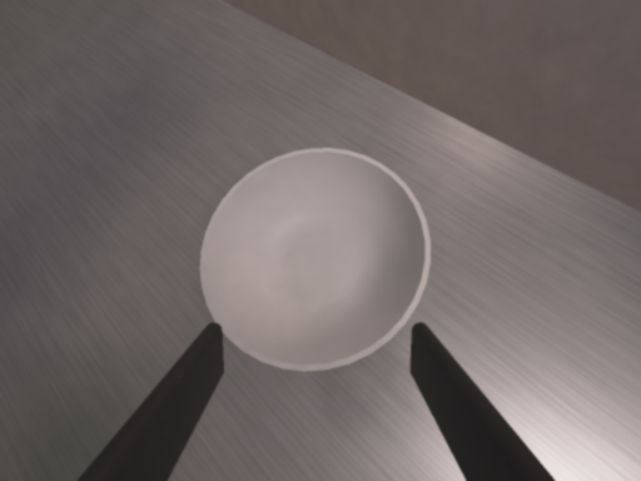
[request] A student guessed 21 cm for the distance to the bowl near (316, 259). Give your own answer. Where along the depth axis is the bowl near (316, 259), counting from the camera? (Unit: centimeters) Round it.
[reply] around 23 cm
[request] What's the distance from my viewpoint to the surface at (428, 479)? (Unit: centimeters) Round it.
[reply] around 18 cm
